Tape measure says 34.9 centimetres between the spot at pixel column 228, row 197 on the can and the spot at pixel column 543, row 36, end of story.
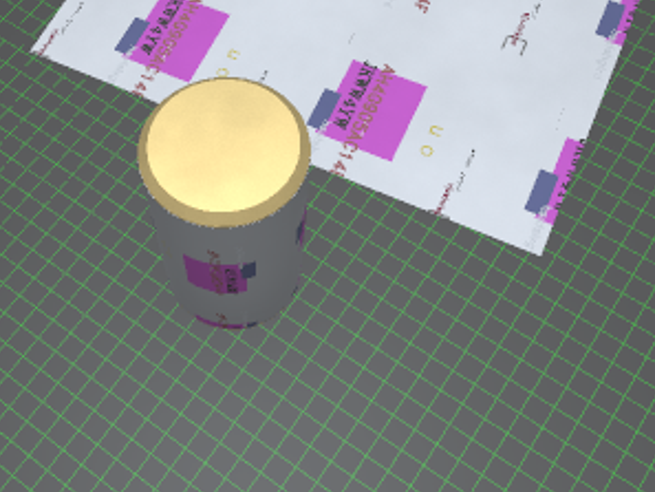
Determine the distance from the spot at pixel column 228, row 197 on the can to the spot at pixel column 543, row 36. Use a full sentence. The vector from the spot at pixel column 228, row 197 on the can to the spot at pixel column 543, row 36 has a length of 34.9 centimetres.
